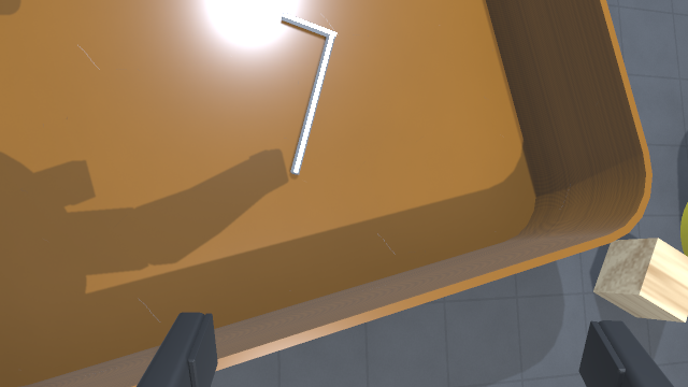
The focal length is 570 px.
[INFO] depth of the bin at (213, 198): 27.1 cm.
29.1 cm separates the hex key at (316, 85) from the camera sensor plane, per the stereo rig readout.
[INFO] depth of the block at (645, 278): 30.5 cm.
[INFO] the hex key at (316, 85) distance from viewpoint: 29.1 cm.
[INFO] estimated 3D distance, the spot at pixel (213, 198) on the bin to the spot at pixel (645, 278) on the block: 23.1 cm.
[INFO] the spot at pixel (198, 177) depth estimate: 27.1 cm.
